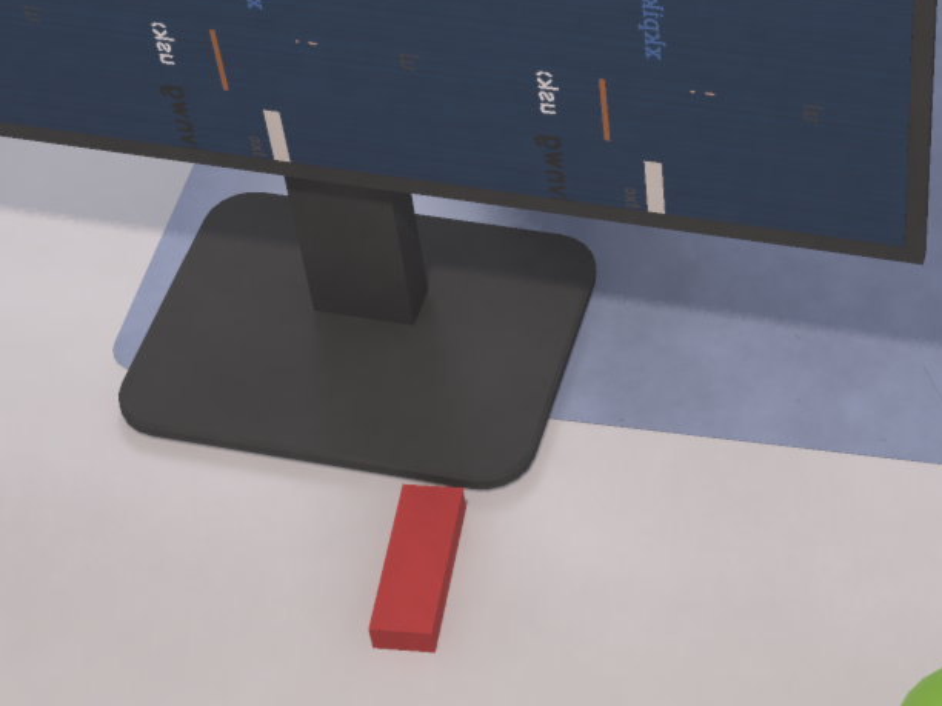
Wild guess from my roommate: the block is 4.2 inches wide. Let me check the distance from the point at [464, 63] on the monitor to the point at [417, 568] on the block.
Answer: around 9.5 inches
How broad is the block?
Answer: around 1.3 inches
